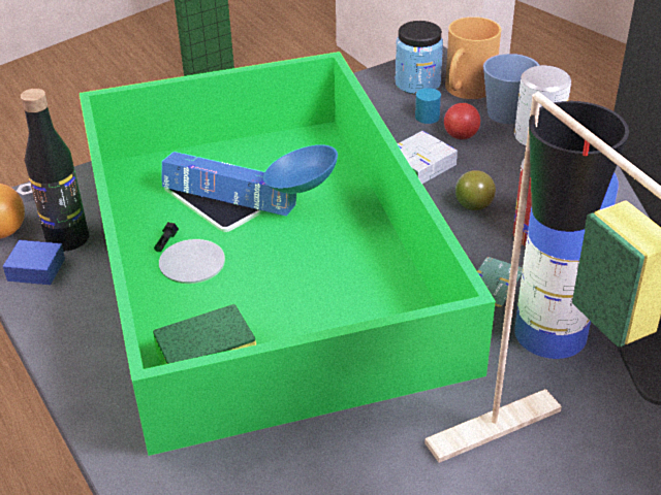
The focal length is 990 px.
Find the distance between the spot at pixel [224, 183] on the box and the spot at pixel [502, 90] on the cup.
46.7 centimetres

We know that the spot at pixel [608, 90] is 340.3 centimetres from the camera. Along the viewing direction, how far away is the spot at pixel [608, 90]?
340.3 centimetres

